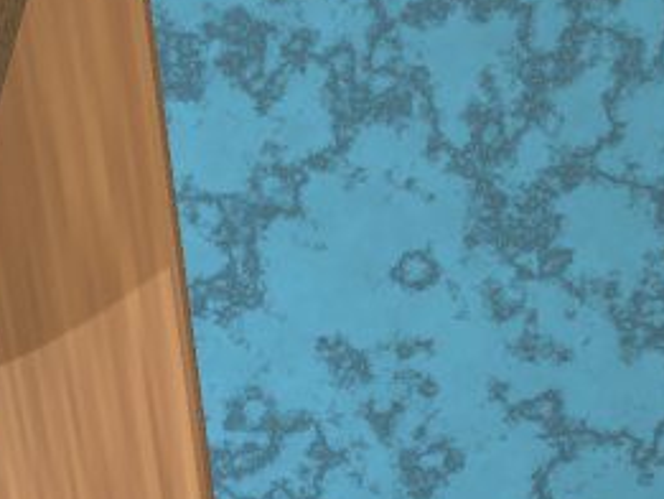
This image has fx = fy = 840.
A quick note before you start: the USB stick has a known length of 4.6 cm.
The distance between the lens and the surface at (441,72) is 110.7 cm.
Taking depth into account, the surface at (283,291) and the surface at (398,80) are 30.4 cm apart.
